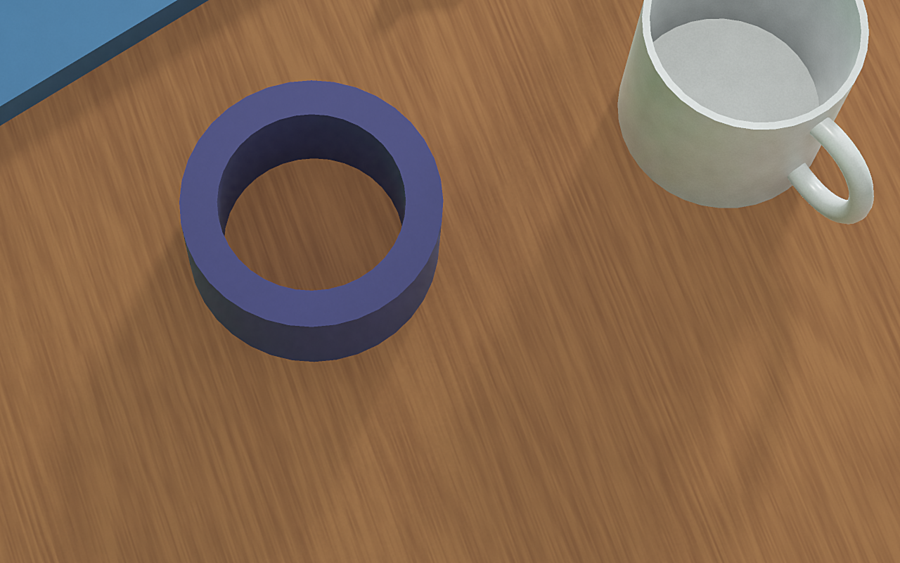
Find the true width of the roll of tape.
10.5 cm

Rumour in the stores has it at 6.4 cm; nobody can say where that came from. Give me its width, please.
10.5 cm

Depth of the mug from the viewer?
95 cm

